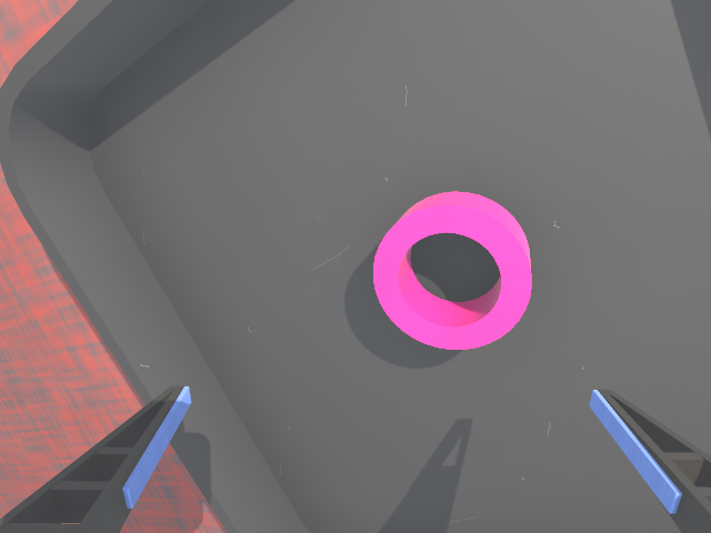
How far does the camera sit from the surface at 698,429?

approx. 149 millimeters

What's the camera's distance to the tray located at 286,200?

approx. 169 millimeters

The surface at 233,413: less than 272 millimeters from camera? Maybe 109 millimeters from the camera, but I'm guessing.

yes

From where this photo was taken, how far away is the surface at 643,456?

approx. 92 millimeters

